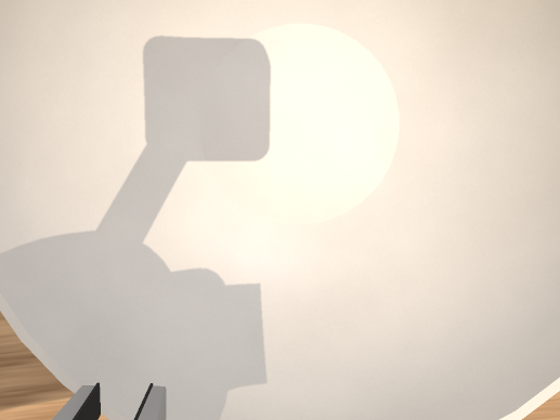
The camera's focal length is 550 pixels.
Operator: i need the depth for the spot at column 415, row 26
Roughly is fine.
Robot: 20 centimetres
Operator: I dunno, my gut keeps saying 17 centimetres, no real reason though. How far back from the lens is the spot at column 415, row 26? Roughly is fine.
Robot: 20 centimetres
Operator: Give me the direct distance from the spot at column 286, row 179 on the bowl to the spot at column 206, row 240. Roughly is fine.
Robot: 4 centimetres
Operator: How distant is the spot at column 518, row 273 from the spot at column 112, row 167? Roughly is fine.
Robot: 14 centimetres
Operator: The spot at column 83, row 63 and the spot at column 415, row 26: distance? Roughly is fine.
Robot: 12 centimetres
